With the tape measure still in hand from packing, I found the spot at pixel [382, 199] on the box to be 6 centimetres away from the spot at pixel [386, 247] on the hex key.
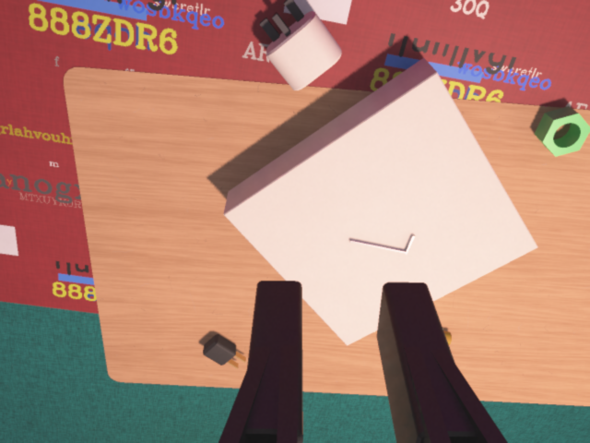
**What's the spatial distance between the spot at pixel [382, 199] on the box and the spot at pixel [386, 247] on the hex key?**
6 centimetres.

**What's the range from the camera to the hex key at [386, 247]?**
56 centimetres.

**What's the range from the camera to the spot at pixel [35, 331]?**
236.7 centimetres.

